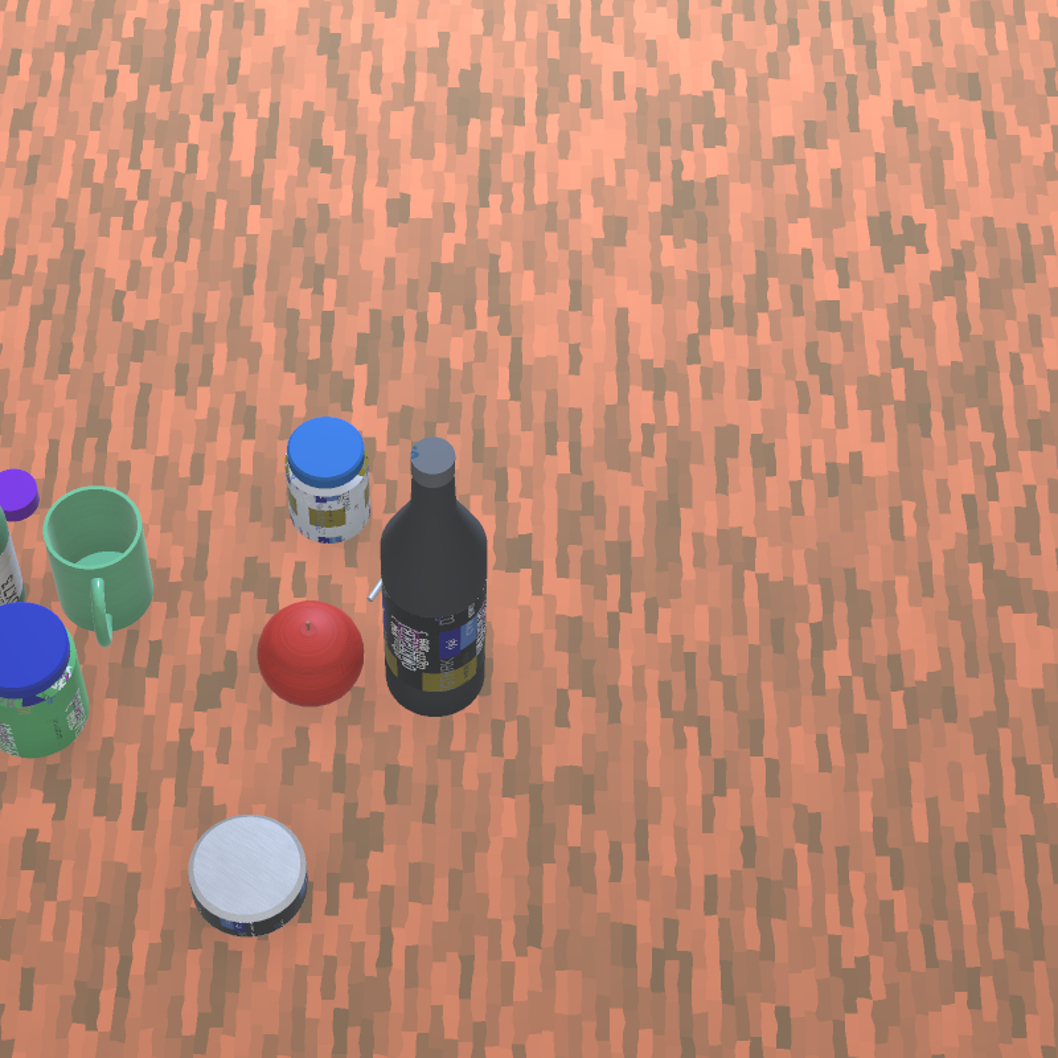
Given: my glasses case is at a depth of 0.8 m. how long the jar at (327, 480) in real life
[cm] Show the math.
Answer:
Distance from the camera: about 203.0 cm
Opposite edges: (321, 417), (334, 543)
Size in the image = sqrt((334 - 321)^2 + (543 - 417)^2) = 127 px
Focal length: about 2620 px
Real size = distance from the camera * size in the image / focal length = 203.0 * 127 / 2620 = 9.8 cm
